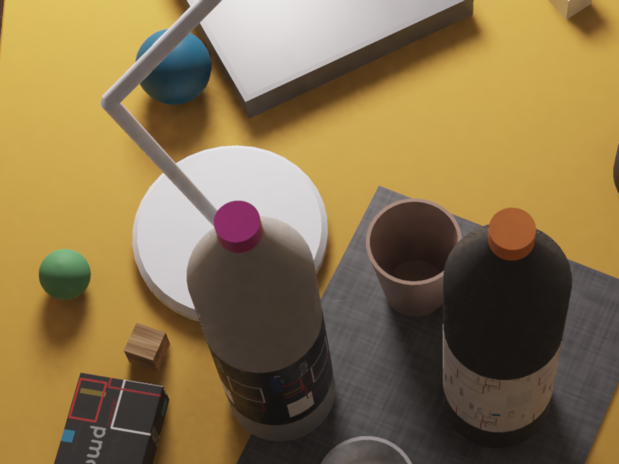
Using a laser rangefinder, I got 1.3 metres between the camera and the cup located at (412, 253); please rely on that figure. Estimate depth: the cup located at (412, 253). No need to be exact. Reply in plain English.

The depth of the cup located at (412, 253) is 1.3 metres.

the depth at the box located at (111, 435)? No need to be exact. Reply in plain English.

The distance from the camera to the box located at (111, 435) is 1.2 metres.

